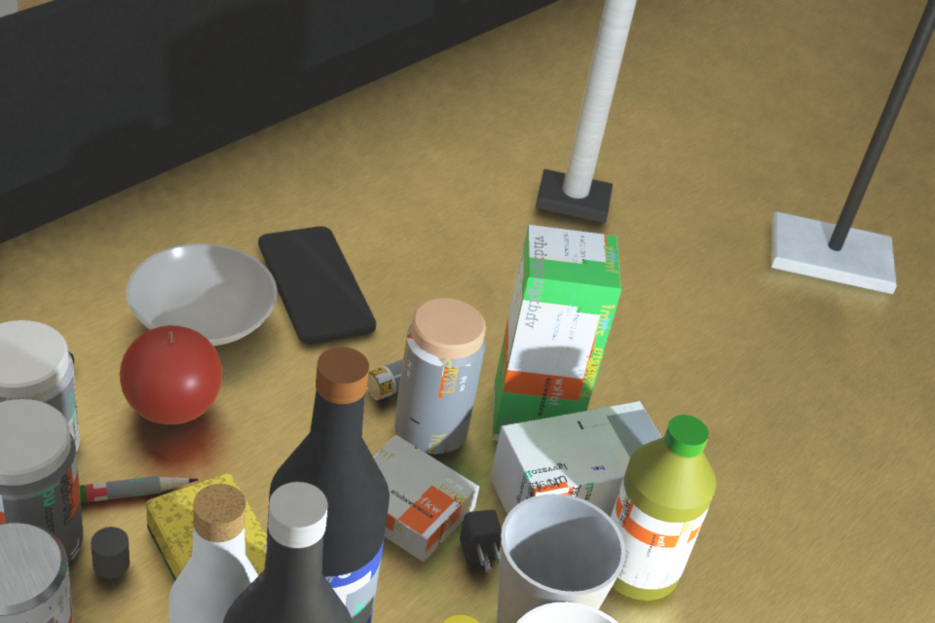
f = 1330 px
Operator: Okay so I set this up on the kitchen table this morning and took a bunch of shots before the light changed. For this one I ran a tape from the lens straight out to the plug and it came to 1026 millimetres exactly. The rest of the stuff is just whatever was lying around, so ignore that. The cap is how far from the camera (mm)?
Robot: 976 millimetres
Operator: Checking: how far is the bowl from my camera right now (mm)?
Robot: 1232 millimetres
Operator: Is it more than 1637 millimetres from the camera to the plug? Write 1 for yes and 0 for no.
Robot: 0
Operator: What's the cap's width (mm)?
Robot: 26 millimetres
